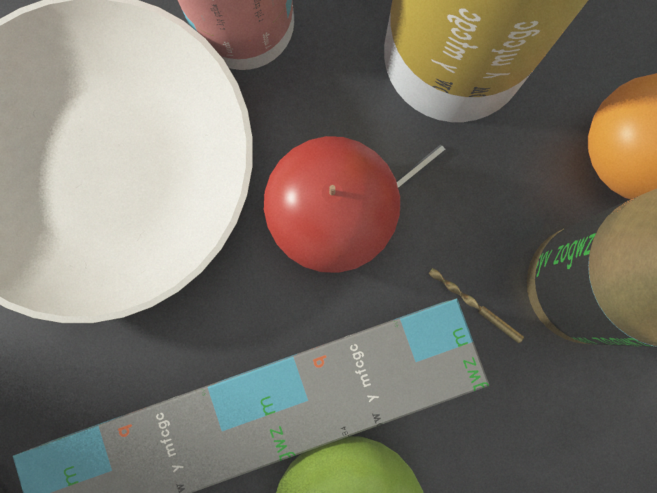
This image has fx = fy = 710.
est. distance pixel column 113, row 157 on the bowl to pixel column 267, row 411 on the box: 15.4cm
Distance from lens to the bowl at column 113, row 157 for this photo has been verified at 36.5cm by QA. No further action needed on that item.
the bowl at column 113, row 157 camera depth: 36.5cm
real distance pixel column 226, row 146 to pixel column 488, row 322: 15.7cm
